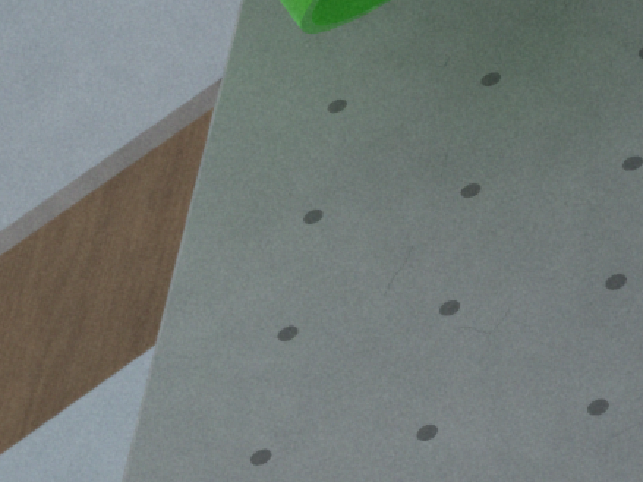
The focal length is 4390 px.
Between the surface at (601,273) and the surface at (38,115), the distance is 89 cm.
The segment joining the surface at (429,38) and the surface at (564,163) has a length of 7 cm.
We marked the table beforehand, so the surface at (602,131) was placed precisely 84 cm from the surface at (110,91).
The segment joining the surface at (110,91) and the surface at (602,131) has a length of 84 cm.
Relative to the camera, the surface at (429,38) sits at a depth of 103 cm.
